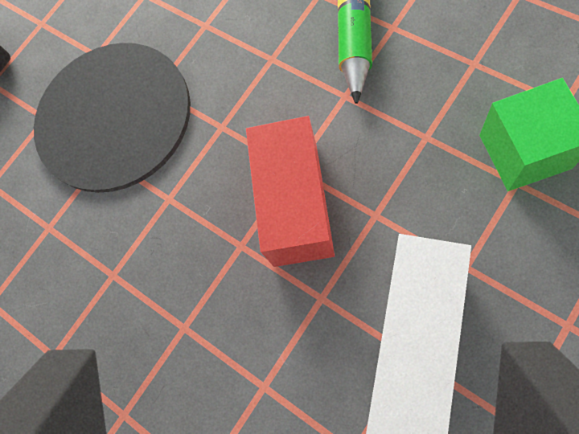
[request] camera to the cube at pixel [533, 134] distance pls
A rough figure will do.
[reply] 21 cm
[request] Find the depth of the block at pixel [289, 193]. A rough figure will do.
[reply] 22 cm
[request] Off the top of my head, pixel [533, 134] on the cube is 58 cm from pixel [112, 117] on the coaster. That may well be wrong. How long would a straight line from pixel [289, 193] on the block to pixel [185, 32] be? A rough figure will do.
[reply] 13 cm
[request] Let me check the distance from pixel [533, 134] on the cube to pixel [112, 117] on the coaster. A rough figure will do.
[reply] 20 cm
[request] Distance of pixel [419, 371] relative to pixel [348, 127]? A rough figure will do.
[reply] 12 cm
